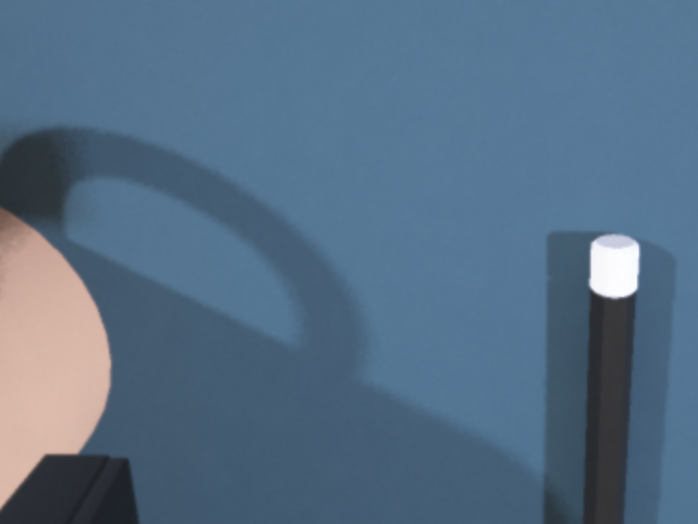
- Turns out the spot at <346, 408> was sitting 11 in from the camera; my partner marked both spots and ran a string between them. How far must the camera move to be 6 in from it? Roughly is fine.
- 5 in
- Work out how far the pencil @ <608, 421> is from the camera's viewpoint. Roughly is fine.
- 10 in
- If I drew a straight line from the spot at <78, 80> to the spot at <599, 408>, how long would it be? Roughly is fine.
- 7 in
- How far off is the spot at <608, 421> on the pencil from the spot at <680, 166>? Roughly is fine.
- 3 in
